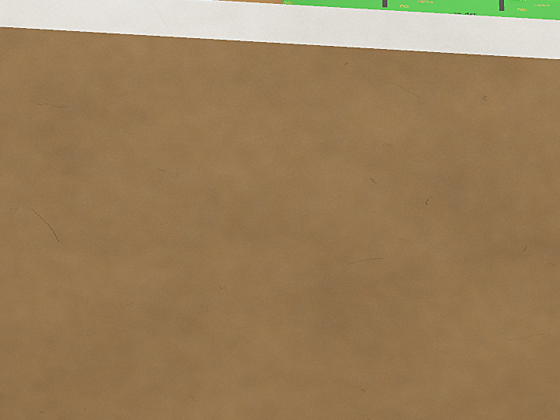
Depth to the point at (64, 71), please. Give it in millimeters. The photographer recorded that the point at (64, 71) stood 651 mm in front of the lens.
651

